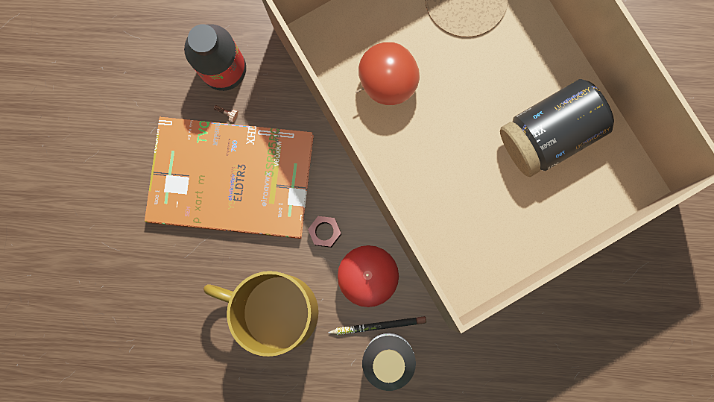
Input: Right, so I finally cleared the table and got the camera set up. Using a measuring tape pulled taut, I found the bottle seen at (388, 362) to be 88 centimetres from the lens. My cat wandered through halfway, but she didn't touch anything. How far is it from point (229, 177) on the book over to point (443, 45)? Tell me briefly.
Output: Straight line: 29.6 centimetres.
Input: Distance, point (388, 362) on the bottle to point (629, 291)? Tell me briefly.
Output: 32.5 centimetres
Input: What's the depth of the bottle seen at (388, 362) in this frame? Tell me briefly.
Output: 88 centimetres, as you mentioned.
